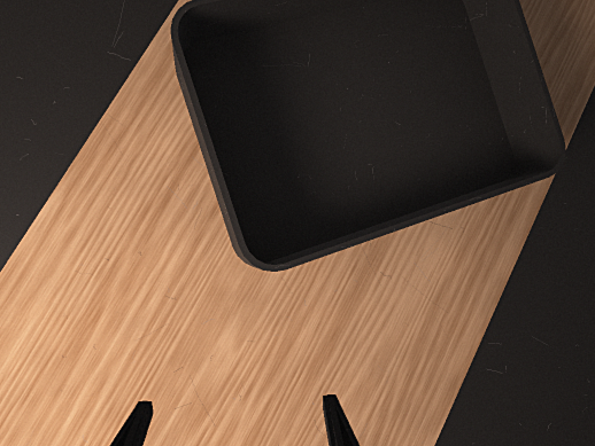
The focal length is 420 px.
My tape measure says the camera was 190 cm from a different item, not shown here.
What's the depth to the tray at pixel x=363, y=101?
Around 27.6 cm.
